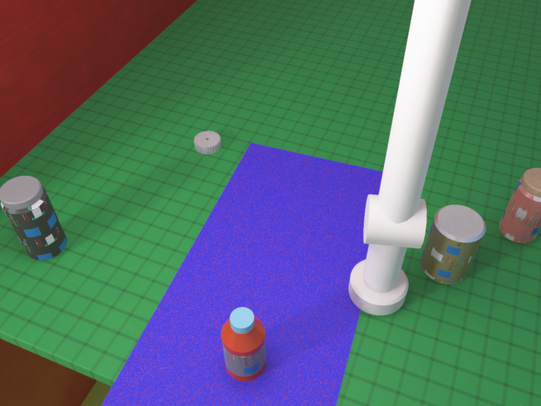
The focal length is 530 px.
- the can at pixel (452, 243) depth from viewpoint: 0.76 meters.
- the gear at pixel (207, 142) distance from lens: 1.043 meters.
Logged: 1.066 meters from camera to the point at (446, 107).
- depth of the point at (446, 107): 1.066 meters.
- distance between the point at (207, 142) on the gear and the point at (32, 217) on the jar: 0.341 meters.
